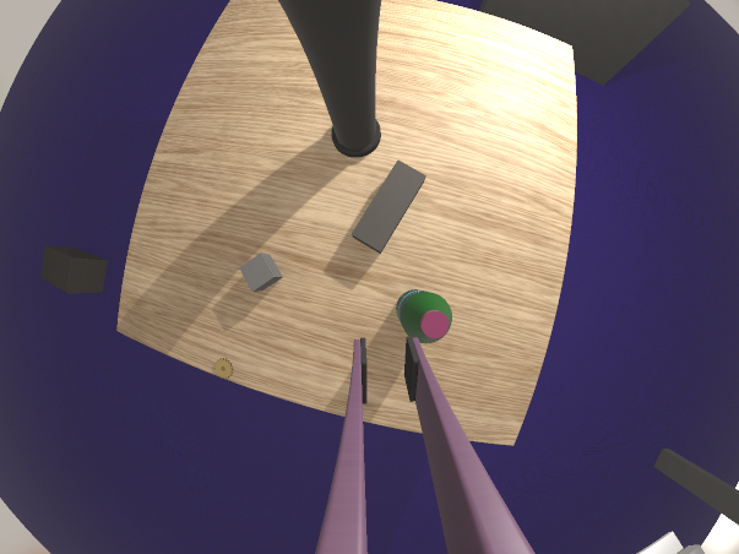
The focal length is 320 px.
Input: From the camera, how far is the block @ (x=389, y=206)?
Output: 50.5 cm
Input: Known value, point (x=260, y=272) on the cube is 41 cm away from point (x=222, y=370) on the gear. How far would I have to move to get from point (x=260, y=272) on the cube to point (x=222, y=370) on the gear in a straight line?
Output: 41 cm
